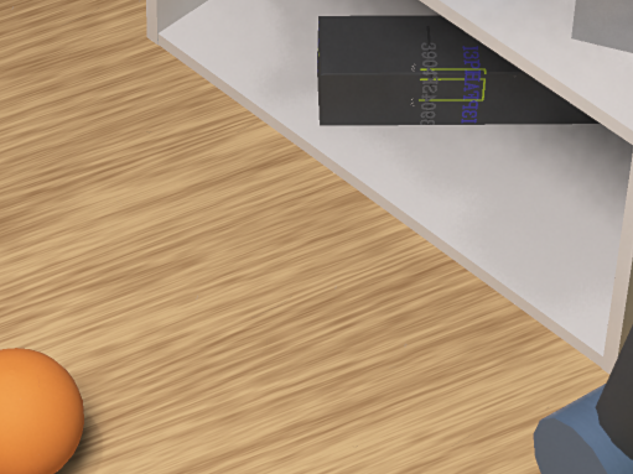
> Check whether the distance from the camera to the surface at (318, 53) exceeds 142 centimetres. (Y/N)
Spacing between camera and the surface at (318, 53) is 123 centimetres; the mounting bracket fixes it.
N
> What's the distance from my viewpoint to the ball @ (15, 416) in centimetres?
107 centimetres
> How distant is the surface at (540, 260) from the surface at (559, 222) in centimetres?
2 centimetres
